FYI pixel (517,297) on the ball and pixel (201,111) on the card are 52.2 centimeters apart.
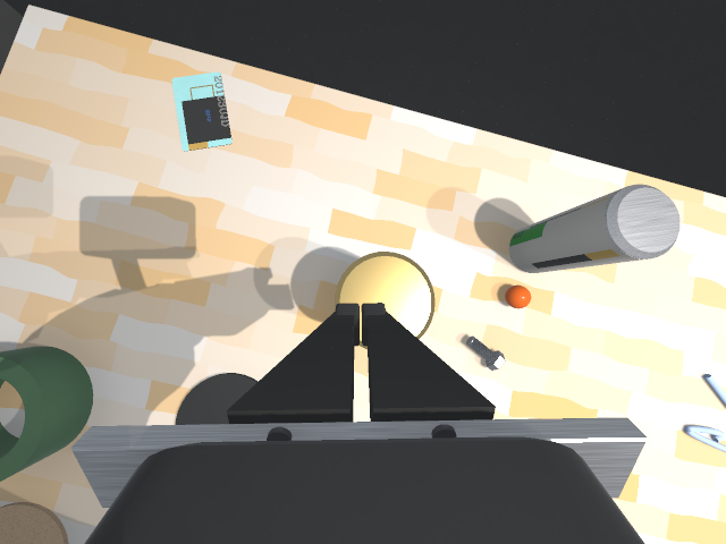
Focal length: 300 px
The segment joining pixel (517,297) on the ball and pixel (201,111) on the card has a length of 52.2 centimeters.
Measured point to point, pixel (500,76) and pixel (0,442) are 230.9 centimeters apart.
